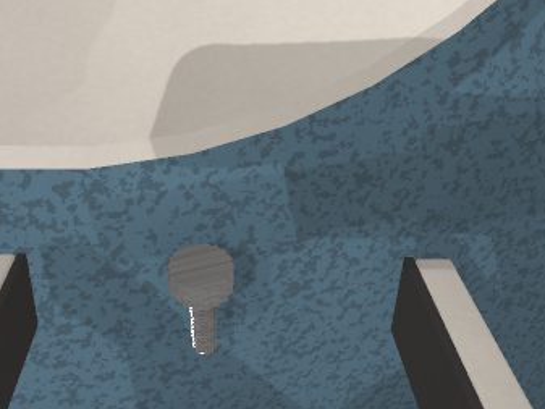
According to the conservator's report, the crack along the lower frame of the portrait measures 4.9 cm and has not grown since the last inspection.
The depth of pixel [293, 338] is 17.4 cm.
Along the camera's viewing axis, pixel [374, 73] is 7.6 cm out.
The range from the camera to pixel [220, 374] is 17.1 cm.
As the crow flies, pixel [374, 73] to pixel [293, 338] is 11.2 cm.
